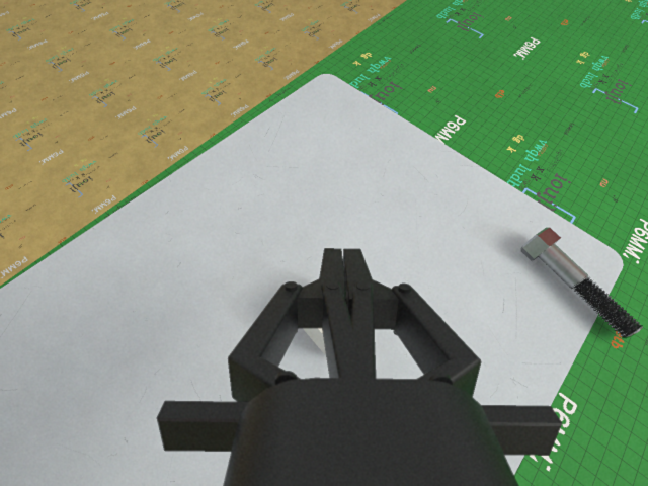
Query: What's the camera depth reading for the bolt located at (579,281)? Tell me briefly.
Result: It's roughly 276 millimetres from the lens.
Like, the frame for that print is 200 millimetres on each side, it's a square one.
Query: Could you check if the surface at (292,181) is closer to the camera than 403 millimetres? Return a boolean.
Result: true
